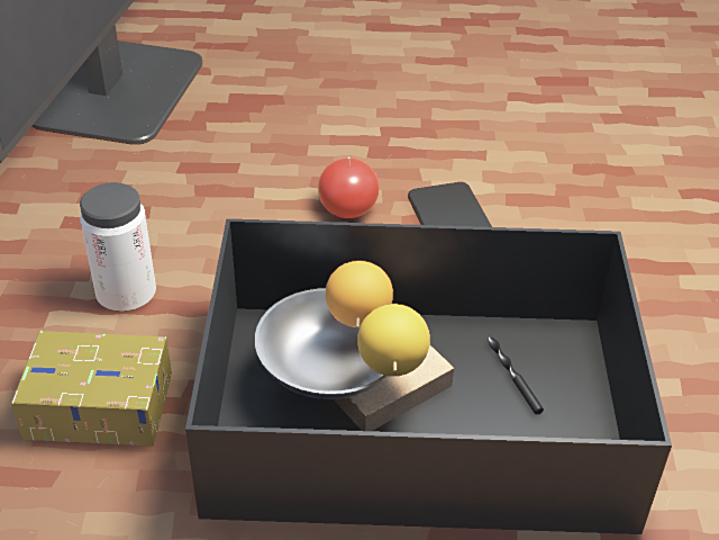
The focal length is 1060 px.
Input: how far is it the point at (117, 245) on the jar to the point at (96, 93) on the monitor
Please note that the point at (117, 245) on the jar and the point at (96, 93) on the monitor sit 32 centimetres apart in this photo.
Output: 32 centimetres
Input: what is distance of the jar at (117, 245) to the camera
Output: 78.7 centimetres
